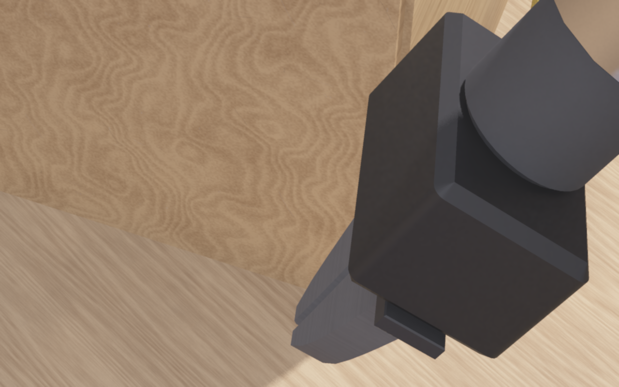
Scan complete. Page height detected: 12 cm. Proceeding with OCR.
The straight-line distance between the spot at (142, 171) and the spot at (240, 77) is 10.4 cm.
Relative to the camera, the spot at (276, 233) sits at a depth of 75.6 cm.
